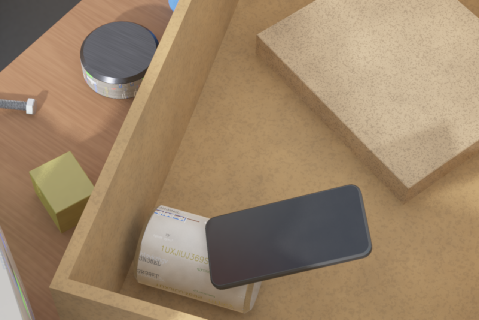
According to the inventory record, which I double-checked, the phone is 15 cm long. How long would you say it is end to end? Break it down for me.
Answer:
Actual span ≈ 15.0 cm (your figure)
There's nothing to calculate: the length is 15.0 cm.
